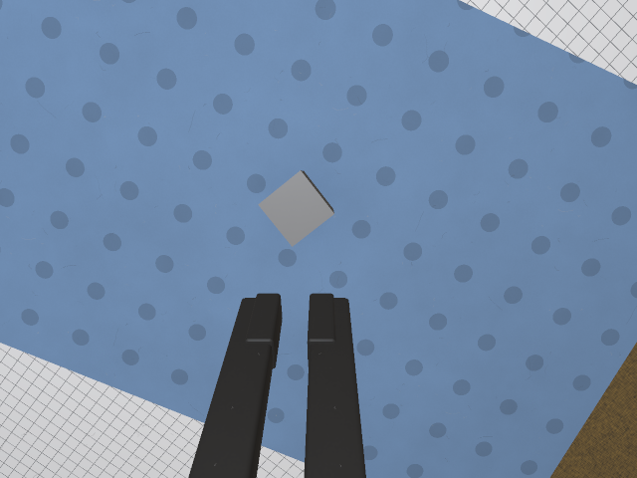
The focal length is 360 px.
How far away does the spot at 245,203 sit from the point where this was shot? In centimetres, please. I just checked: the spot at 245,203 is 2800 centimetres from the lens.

It looks closer to 22.4 centimetres, so I'd double-check that 2800 centimetres.

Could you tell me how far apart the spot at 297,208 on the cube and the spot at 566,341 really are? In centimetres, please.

Roughly 19.8 centimetres.

